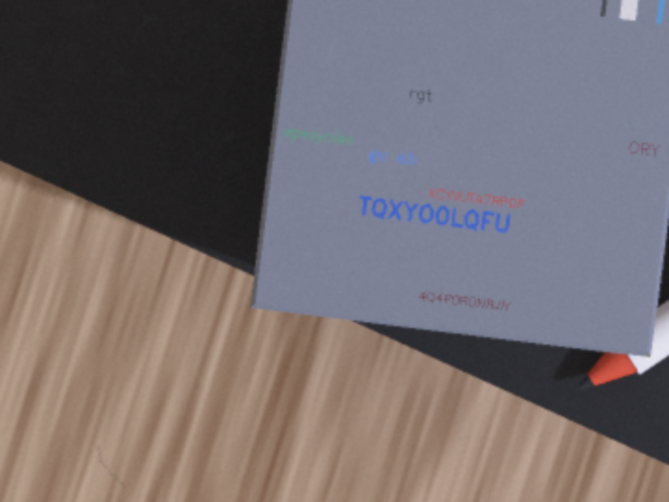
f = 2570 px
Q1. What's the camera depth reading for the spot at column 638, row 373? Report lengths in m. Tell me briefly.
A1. The distance between the lens and the spot at column 638, row 373 is 0.64 m.

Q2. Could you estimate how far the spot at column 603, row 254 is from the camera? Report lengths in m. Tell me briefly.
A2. Measured from the camera, the spot at column 603, row 254 is 0.444 m away.

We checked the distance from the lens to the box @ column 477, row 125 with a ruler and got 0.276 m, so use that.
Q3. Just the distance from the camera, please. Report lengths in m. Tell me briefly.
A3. Along the camera's viewing axis, the box @ column 477, row 125 is 0.276 m out.

